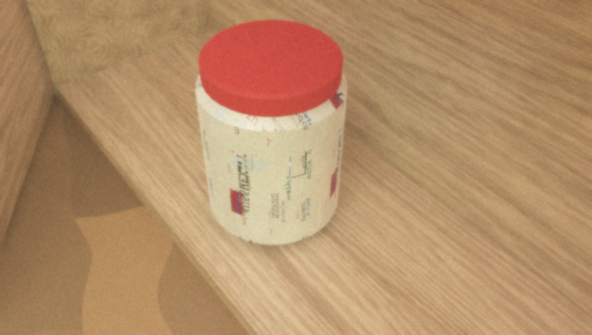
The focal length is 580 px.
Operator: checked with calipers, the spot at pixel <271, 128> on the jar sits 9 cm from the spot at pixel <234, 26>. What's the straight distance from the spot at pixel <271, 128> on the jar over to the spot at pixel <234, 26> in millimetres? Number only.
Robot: 90
